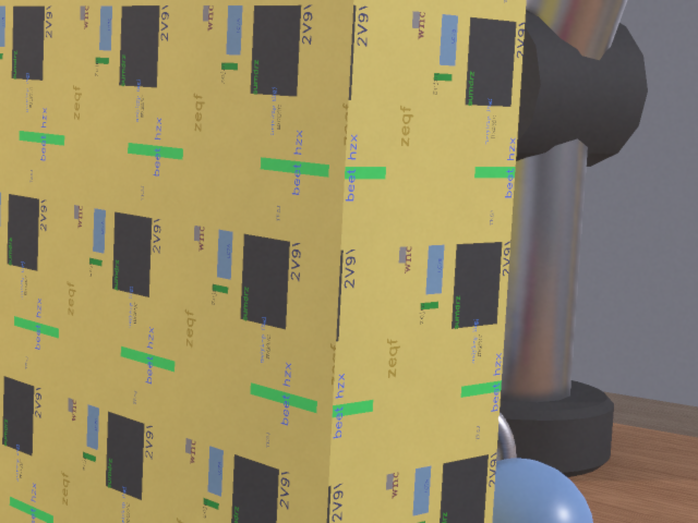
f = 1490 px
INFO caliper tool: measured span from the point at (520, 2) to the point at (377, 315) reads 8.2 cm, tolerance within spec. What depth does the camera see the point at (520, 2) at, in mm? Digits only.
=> 348
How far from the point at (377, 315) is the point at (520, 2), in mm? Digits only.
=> 82
